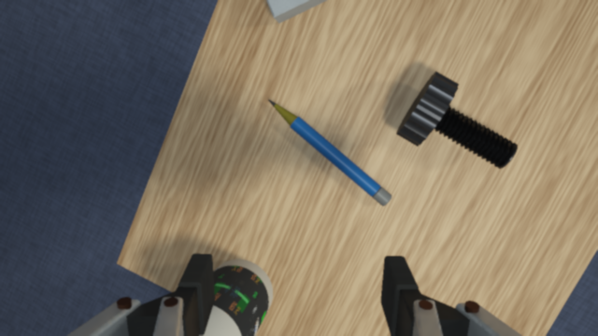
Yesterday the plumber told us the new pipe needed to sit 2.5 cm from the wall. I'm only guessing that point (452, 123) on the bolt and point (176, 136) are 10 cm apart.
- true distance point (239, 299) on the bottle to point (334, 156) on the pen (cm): 12
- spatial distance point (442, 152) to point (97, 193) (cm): 28
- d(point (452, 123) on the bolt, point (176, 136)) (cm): 21
